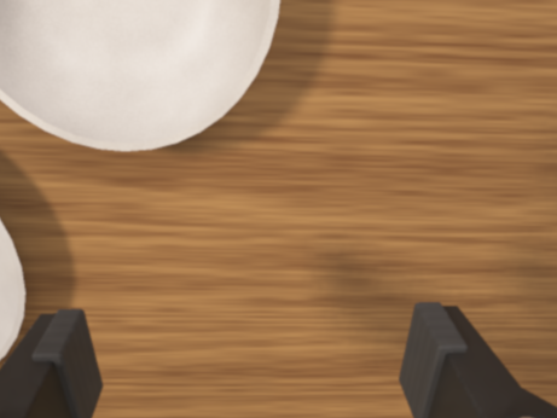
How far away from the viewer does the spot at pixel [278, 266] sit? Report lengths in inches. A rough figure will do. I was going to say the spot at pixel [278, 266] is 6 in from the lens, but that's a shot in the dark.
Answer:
~9 in
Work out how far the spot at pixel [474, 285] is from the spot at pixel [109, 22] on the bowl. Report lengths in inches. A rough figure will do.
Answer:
~9 in
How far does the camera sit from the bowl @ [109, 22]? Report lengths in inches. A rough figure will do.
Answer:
~7 in
